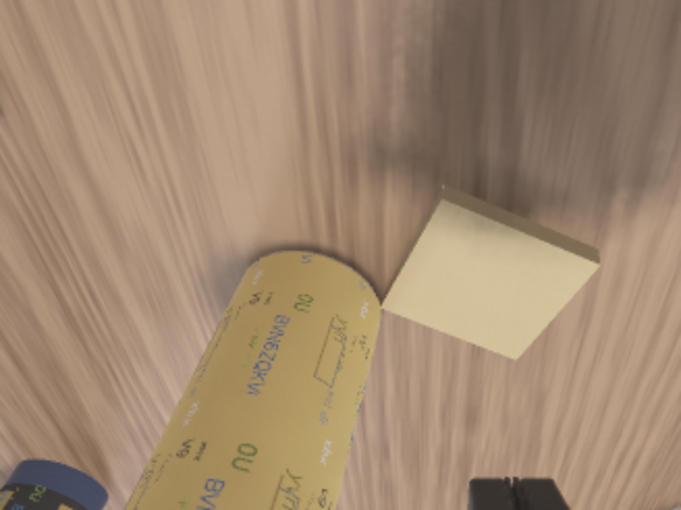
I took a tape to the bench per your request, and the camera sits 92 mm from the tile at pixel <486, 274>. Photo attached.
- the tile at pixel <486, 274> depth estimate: 92 mm.
